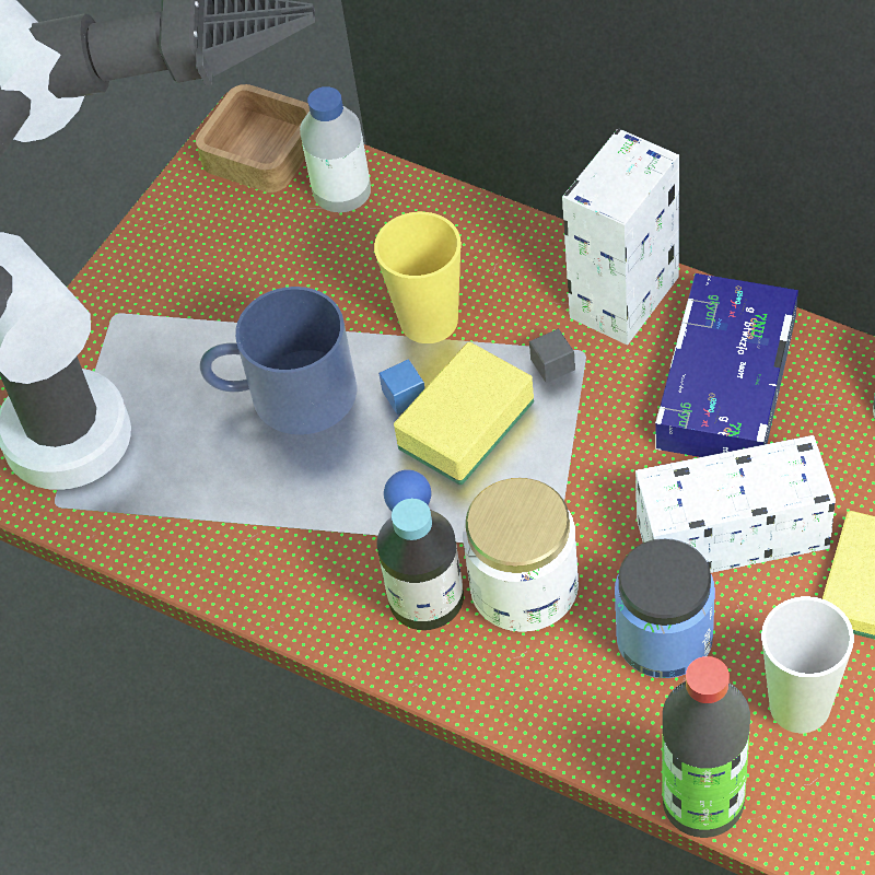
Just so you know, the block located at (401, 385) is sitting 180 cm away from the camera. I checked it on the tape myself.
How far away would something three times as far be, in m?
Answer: 5.4m
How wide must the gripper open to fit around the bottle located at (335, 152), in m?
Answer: Approx. 0.05m
